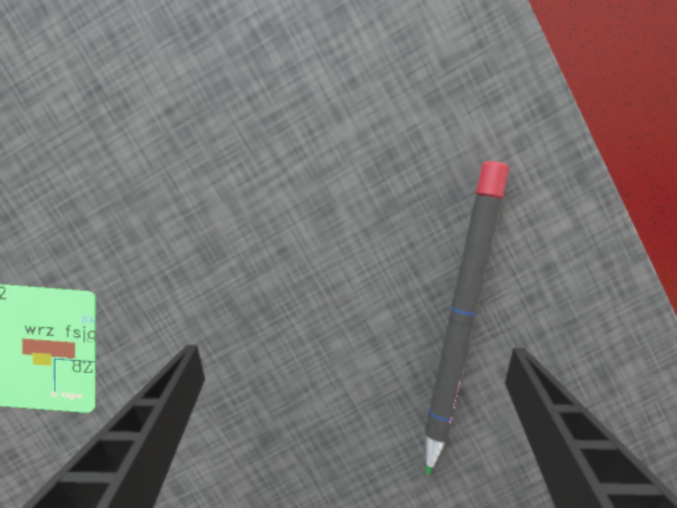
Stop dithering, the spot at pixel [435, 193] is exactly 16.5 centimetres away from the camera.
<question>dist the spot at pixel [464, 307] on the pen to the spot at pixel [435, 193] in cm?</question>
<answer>4.8</answer>
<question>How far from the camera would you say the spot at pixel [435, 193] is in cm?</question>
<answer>16.5</answer>
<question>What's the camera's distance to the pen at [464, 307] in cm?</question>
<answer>16</answer>
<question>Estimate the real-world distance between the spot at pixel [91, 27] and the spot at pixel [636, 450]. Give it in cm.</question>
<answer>29</answer>
